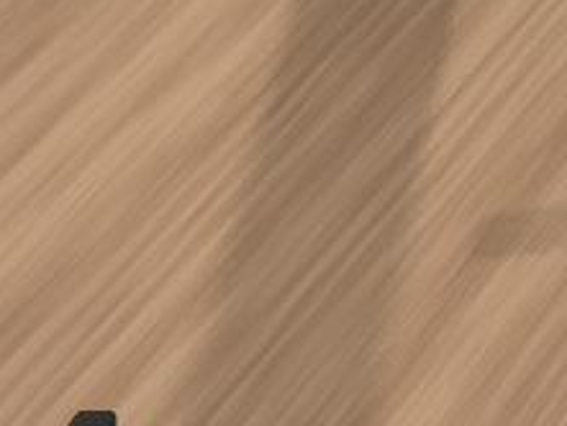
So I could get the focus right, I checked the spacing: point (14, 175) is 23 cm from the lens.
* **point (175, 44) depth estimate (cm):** 23.9
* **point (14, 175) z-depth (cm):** 23
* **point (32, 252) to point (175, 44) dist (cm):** 8.6
